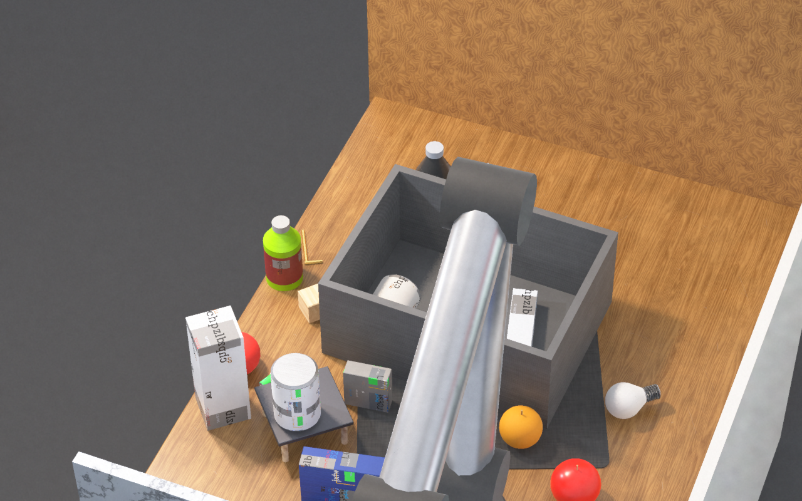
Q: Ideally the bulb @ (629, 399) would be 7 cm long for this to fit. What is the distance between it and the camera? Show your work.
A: Real size: about 8.1 cm
Opposite edges: (605, 400), (653, 400)
Size in the image = 653 - 605 = 48 px
Focal length: about 2090 px
Depth = focal length * real size / size in the image = 2090 * 8.1 / 48 = 352.7 cm
